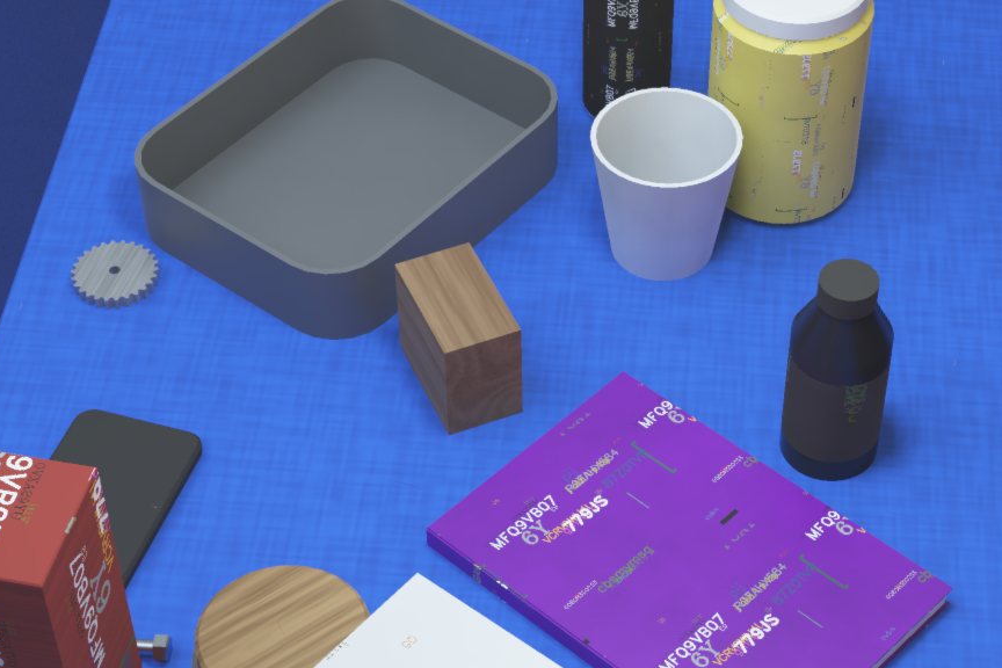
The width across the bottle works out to 5 cm.
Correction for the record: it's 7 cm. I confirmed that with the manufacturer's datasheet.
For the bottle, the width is 7 cm.
